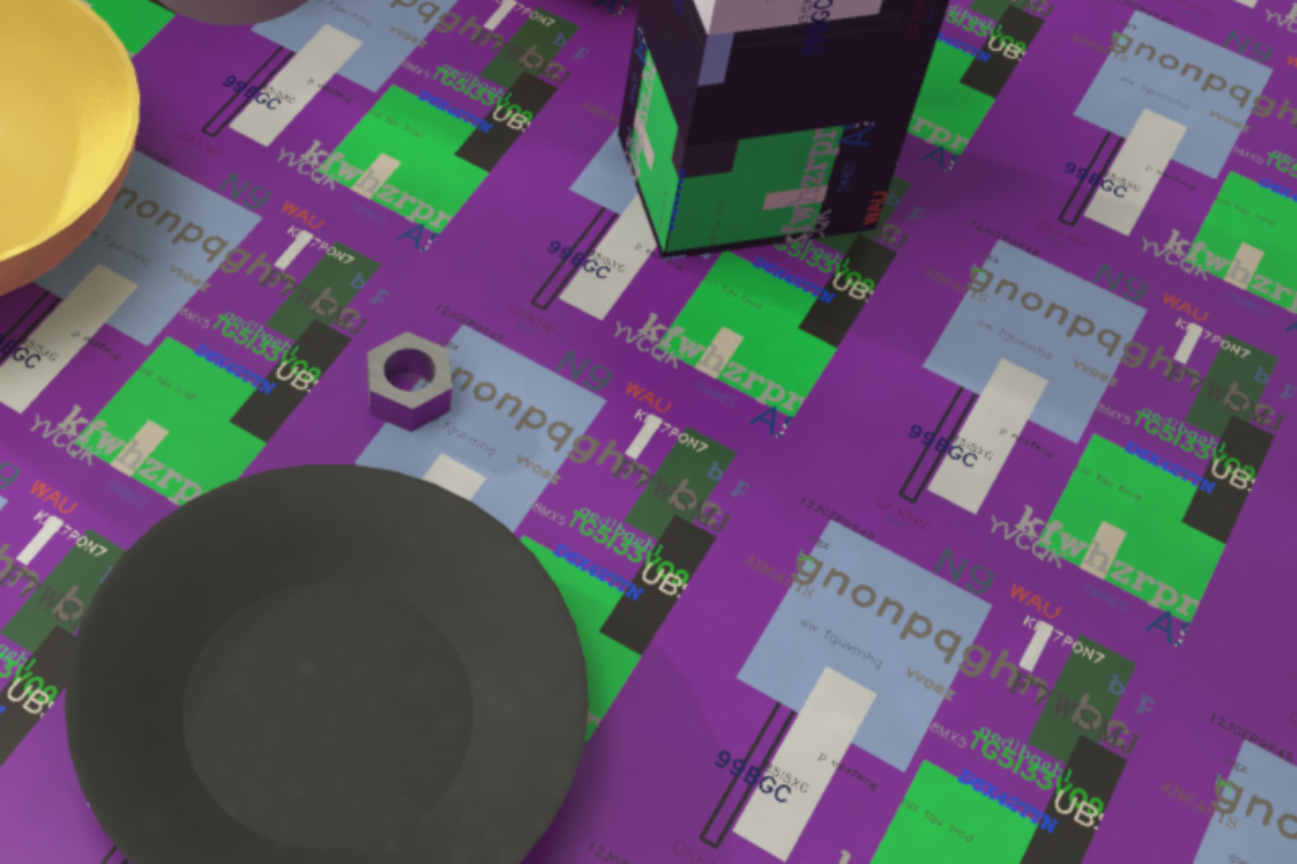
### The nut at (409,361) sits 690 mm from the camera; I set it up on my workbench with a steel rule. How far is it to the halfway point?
345 mm.

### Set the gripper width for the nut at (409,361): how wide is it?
26 mm.

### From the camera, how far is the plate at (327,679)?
622 mm.

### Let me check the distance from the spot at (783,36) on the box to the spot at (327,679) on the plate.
235 mm.

